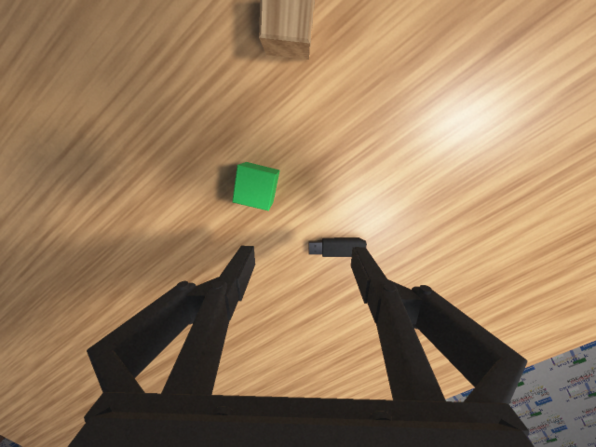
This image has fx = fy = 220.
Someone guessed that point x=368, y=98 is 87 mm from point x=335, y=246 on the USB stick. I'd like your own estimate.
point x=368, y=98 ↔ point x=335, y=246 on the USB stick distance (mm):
115
